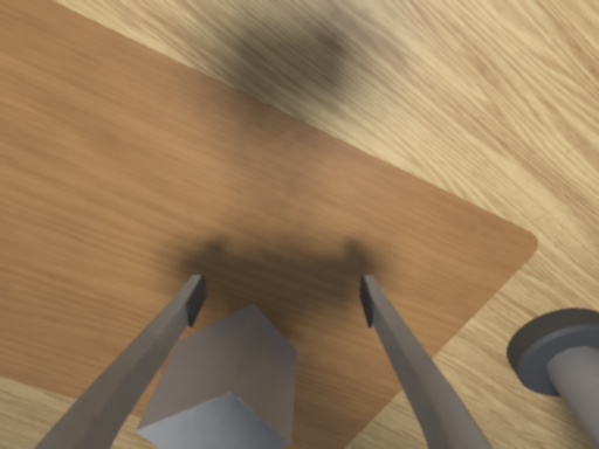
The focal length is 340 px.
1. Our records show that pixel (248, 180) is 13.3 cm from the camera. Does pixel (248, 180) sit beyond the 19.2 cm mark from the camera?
no
